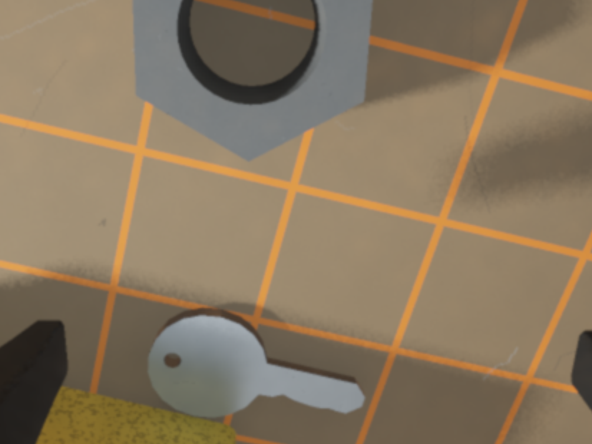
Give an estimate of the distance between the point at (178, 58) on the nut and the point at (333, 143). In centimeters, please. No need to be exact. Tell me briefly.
approx 4 centimetres
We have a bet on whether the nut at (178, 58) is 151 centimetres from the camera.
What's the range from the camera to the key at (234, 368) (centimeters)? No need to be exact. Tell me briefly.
Looks like 14 centimetres.
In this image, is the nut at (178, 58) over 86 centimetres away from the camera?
No
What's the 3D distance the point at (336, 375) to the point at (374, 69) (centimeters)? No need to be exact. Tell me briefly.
Looks like 7 centimetres.
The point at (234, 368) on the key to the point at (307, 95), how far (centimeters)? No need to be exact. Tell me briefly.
Roughly 7 centimetres.
